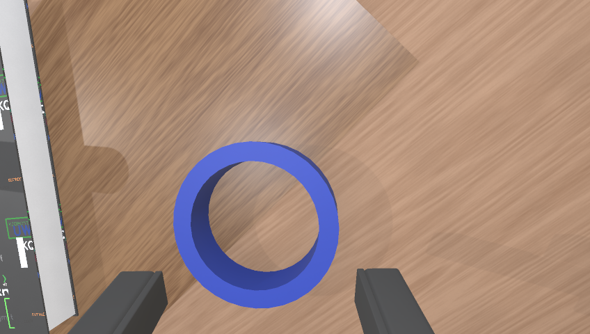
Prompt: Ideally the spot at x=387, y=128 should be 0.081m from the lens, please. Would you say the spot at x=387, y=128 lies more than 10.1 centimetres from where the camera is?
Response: Yes

